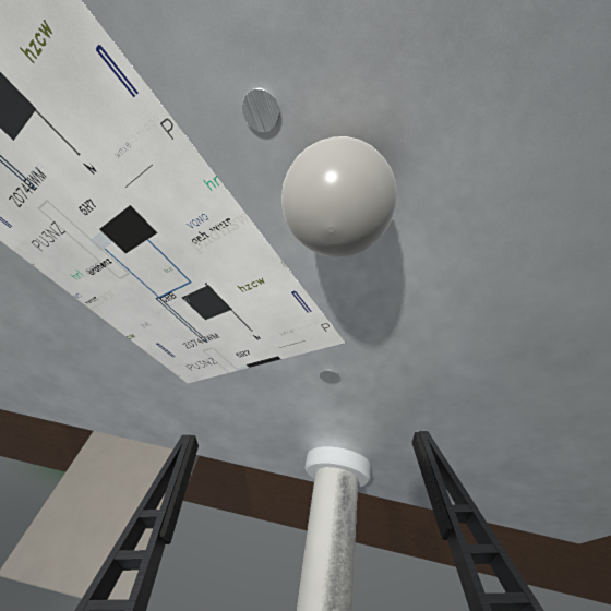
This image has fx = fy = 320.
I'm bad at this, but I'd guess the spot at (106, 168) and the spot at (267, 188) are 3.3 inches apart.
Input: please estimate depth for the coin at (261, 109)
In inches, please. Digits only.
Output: 6.5
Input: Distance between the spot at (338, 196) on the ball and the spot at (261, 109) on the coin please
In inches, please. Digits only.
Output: 2.8
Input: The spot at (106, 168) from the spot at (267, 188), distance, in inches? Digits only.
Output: 4.2
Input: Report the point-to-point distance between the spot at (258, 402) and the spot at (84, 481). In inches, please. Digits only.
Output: 55.8
